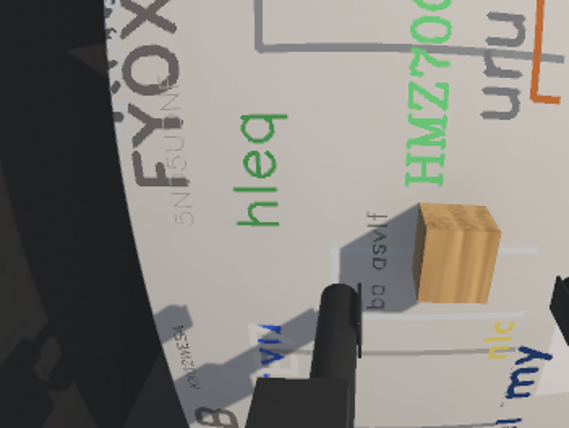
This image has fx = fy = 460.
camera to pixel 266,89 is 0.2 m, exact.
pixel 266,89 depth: 0.2 m.
